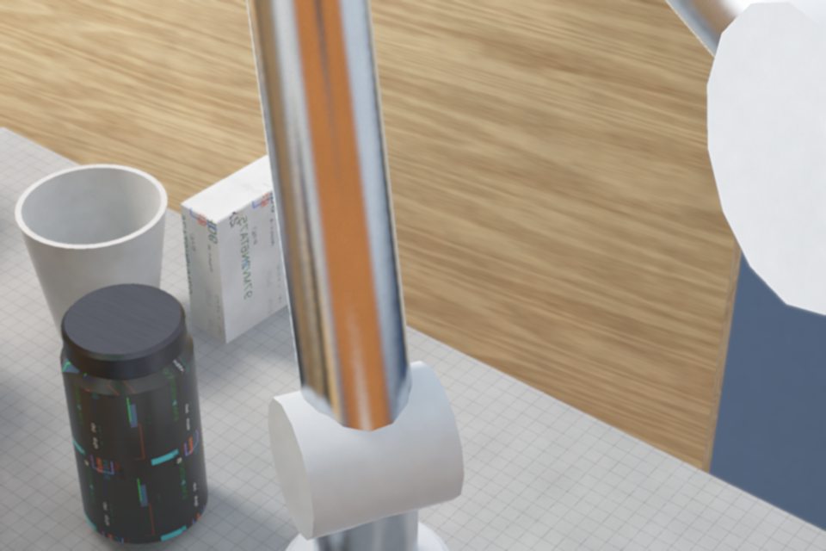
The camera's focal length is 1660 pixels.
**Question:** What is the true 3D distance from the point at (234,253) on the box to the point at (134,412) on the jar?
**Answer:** 174 millimetres

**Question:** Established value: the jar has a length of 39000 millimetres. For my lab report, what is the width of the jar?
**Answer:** 60 millimetres

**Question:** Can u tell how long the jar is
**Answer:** I think there's been a mix-up: it looks like 128 millimetres, not 39000 millimetres.

